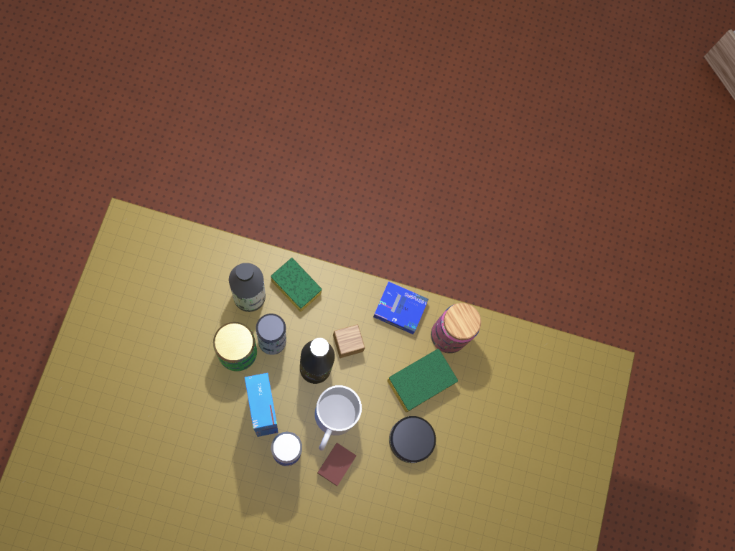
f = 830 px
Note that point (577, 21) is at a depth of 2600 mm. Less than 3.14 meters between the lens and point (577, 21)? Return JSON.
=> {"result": true}
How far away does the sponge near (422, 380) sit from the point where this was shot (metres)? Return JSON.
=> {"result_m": 1.56}
